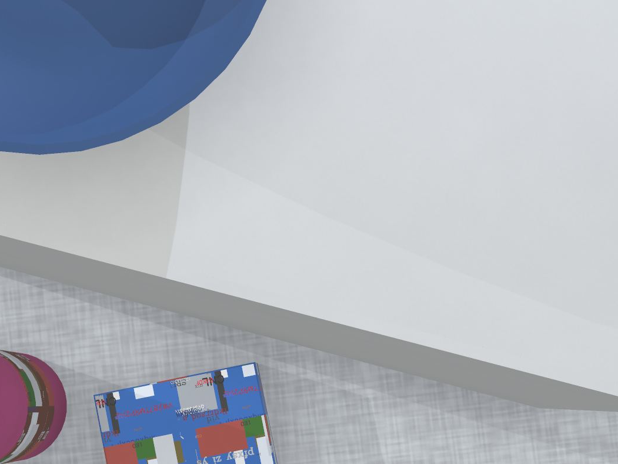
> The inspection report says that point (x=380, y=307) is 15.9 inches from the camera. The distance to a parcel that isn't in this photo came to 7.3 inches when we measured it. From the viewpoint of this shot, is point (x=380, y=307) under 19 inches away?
Yes
